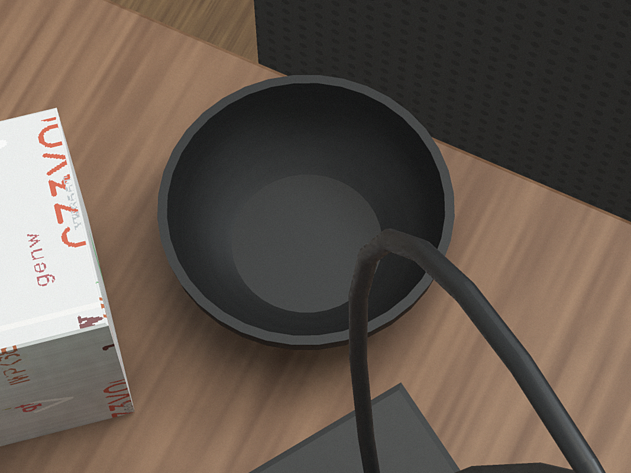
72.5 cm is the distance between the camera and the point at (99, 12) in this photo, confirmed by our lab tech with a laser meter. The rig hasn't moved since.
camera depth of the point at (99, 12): 72.5 cm
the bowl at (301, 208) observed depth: 68.6 cm
